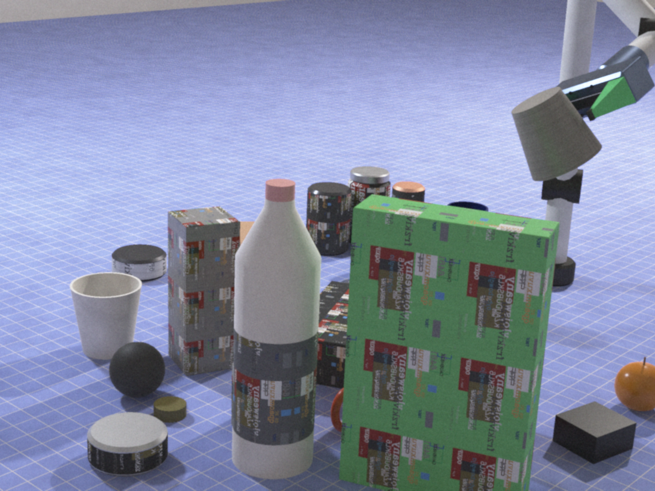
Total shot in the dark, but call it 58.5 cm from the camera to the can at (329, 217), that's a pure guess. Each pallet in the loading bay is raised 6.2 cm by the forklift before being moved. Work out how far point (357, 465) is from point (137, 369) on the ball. Going straight from point (137, 369) on the ball to point (357, 465) covers 30 cm.
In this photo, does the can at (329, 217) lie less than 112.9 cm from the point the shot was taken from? No
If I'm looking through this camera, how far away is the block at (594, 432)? Measured from the camera, the block at (594, 432) is 120.4 cm away.
